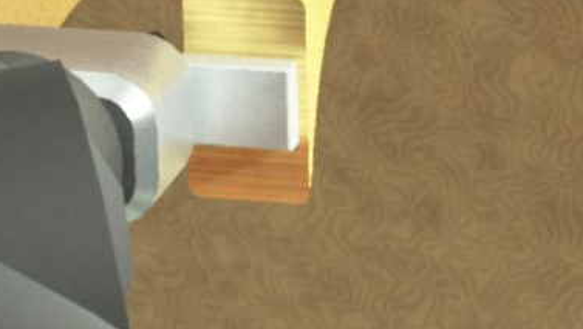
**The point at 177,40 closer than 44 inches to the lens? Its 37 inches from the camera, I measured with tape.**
Yes

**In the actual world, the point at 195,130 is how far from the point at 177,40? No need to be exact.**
Straight line: 8 inches.

